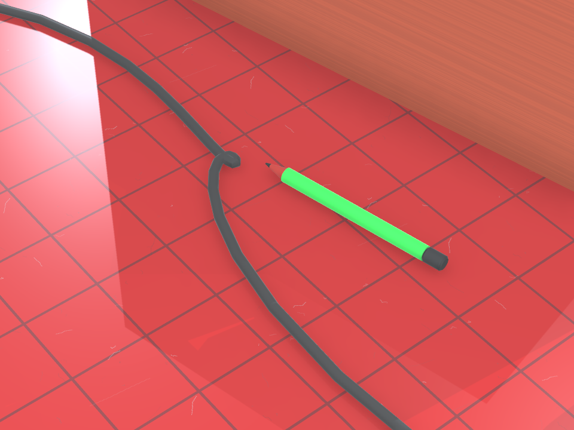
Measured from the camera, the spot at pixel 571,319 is 72.2 cm away.
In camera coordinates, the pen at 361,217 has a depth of 75.9 cm.
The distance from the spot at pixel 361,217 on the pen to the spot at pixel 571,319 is 12.8 cm.
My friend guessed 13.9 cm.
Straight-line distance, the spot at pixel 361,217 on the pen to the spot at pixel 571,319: 12.8 cm.
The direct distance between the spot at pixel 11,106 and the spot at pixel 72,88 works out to 3.9 cm.
